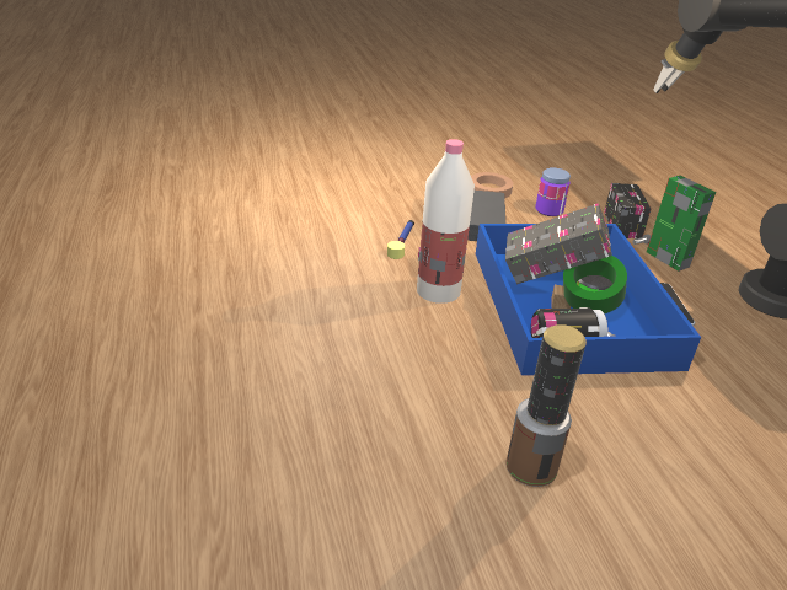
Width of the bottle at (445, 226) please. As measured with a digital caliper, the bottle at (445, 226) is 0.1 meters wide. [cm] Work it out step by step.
Actual size = 10.0 cm (your figure)
So the width is 10.0 cm.
